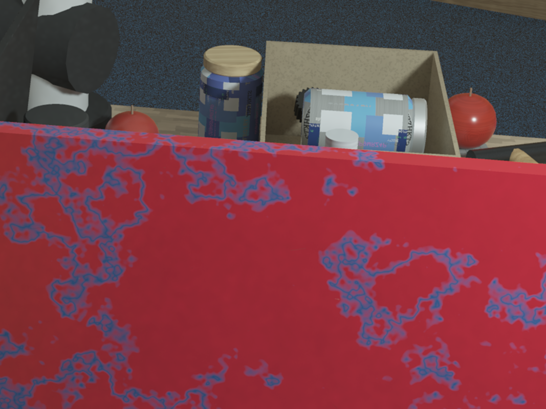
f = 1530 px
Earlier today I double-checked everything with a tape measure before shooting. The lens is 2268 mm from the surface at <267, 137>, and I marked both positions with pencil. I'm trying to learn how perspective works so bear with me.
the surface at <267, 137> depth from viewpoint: 2268 mm
